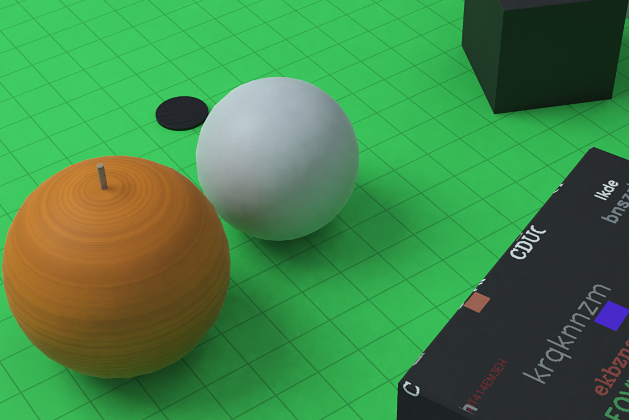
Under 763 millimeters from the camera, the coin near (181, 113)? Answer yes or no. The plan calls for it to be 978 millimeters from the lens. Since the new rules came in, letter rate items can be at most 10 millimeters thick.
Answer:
yes
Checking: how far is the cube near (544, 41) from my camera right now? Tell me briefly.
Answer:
Depth: 561 millimeters.
